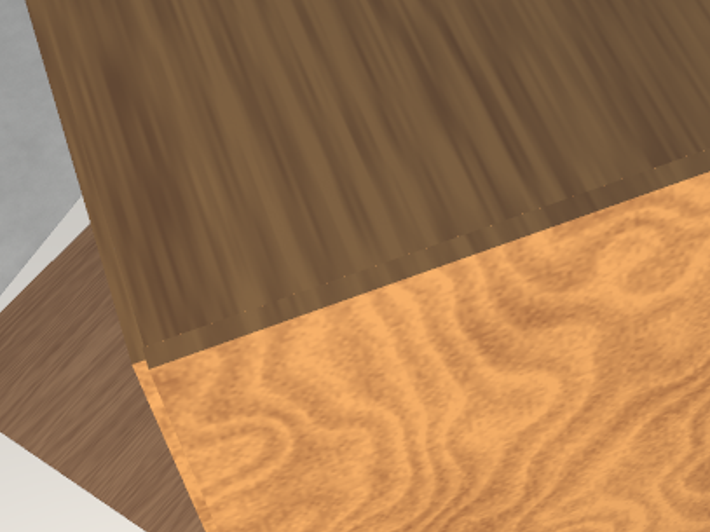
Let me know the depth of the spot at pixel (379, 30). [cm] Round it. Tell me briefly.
It's 49 centimeters away.
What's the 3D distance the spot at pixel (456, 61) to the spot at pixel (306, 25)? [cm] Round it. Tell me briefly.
Somewhere around 5 centimeters.
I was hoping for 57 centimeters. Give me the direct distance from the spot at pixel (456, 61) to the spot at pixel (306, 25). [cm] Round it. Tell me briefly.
It's about 5 centimeters.
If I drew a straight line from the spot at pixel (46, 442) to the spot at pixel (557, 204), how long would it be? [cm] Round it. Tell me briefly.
~70 centimeters
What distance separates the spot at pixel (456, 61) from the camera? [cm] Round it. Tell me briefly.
I'd estimate 48 centimeters.
